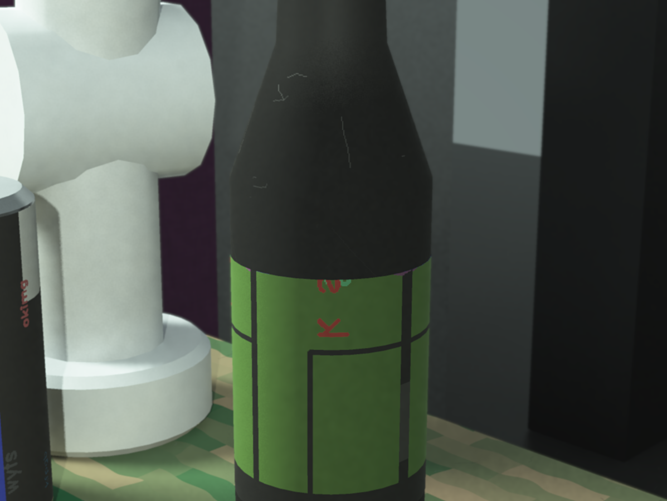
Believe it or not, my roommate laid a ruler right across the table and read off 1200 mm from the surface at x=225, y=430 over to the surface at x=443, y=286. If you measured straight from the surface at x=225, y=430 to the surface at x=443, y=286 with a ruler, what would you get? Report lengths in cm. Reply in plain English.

The distance from the surface at x=225, y=430 to the surface at x=443, y=286 is 120 centimeters.

